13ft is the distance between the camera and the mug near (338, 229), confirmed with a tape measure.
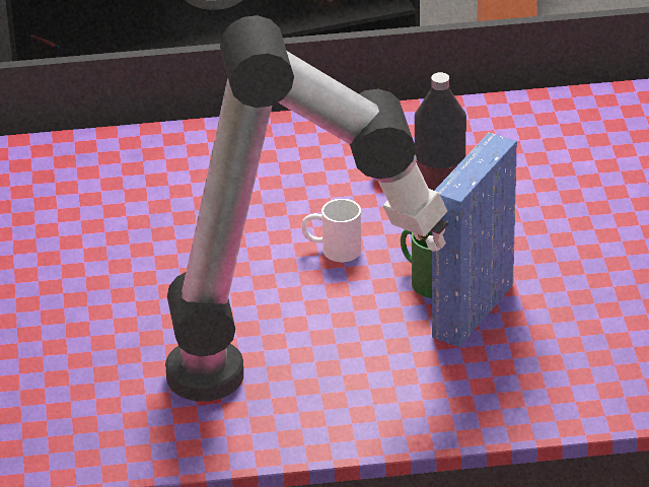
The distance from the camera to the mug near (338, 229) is 13ft.
